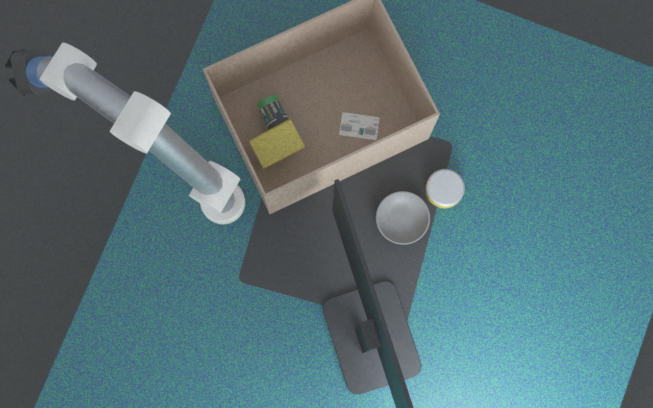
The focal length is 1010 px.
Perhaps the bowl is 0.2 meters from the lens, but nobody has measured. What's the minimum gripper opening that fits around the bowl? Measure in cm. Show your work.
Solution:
Depth: about 224.1 cm
Edge pixels: (379, 206), (426, 229)
Span in the image = sqrt((426 - 379)^2 + (229 - 206)^2) = 52 px
Actual span = depth * span in the image / focal length = 224.1 * 52 / 1010 = 11.5 cm
